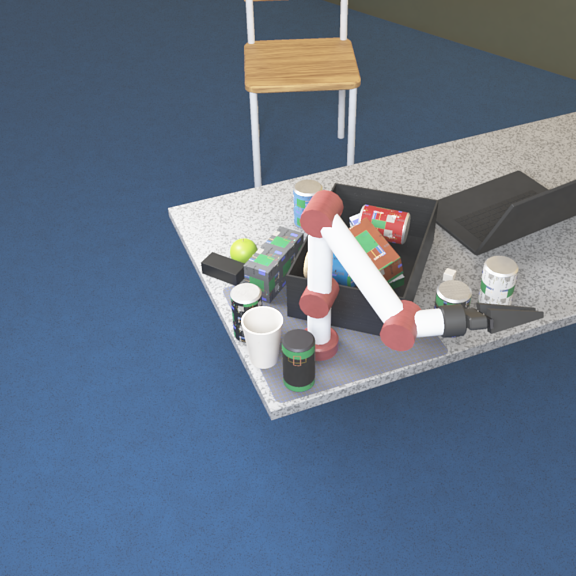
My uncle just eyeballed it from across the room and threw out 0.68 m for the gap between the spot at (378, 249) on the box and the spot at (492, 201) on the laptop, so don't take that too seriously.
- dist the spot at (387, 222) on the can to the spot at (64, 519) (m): 1.16
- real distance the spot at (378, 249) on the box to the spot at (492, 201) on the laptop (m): 0.53
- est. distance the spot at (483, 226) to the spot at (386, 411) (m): 0.67
